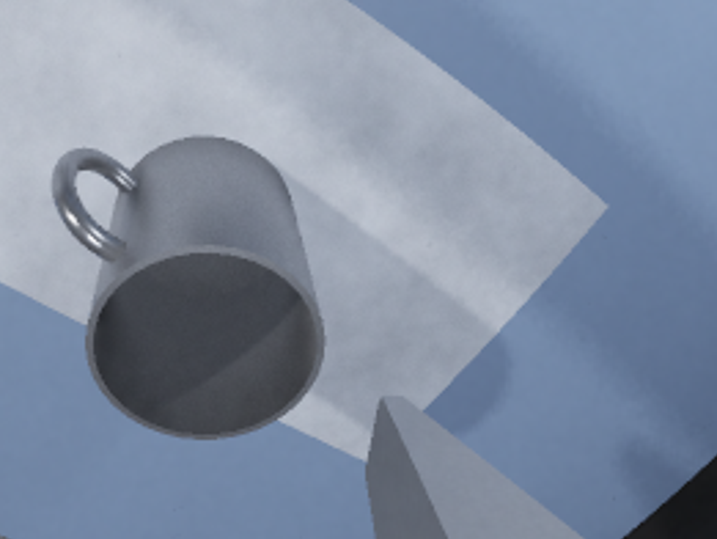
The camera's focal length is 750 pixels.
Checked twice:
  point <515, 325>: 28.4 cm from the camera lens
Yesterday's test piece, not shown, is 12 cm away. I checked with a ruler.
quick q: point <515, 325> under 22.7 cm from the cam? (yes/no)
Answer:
No
